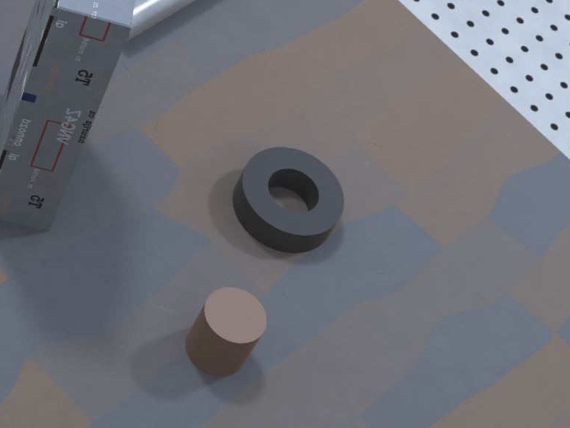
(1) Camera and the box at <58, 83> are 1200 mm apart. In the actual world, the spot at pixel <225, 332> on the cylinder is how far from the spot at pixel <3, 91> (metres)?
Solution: 0.286 metres.
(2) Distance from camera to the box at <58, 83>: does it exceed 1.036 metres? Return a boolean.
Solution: True
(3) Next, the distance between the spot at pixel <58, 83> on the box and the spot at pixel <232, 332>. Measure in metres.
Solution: 0.225 metres.
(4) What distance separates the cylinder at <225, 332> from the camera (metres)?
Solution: 1.276 metres.
